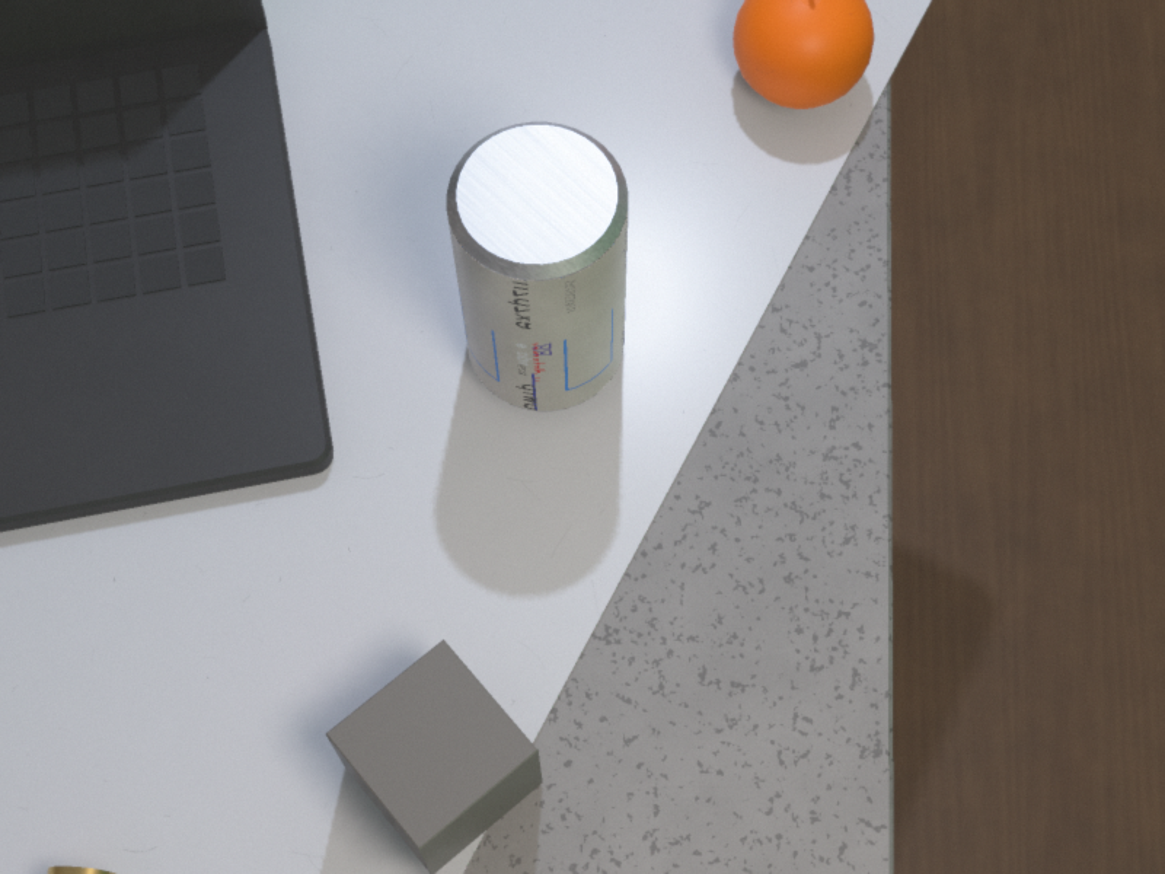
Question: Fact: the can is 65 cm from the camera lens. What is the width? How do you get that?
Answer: Distance from the camera = 65.0 cm, as given
Edges: (456, 266), (625, 266)
Span in pixels = 625 − 456 = 169 px
Focal length ≈ 1760 px
Physical span = distance from the camera × span in pixels ÷ focal length = 65.0 × 169 ÷ 1760 = 6.2 cm
